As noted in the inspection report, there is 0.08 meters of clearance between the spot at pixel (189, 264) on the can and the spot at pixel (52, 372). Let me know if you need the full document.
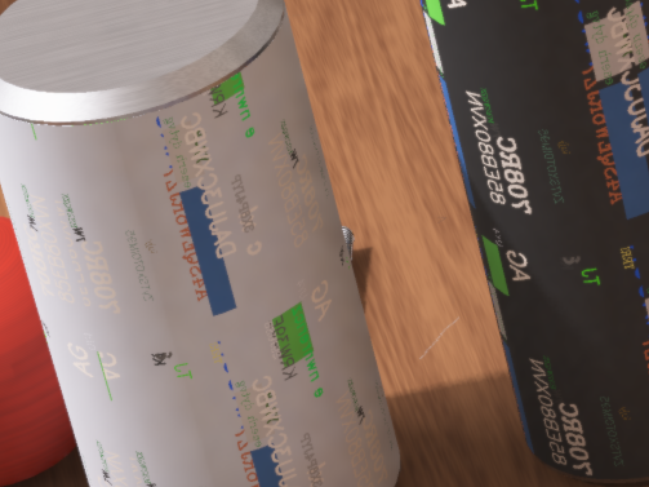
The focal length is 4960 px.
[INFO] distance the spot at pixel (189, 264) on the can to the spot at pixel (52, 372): 0.08 meters
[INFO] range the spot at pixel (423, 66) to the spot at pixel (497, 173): 0.216 meters
